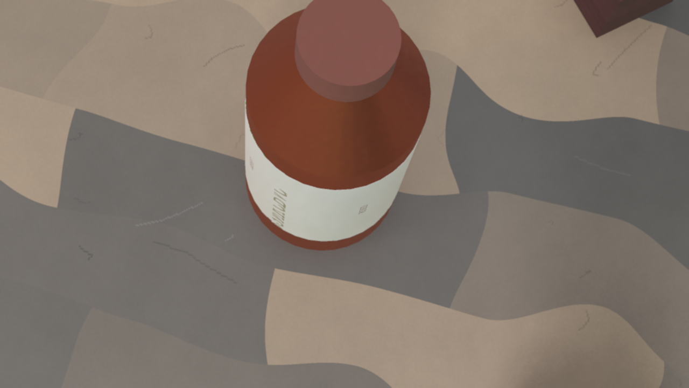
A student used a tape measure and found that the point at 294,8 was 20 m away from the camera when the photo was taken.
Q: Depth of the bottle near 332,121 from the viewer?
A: 15.1in
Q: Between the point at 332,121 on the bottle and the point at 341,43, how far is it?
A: 1.1in
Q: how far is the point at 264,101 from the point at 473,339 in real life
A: 5.6in
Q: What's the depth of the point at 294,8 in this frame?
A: It looks closer to 20.4in, so I'd double-check that 20 m.
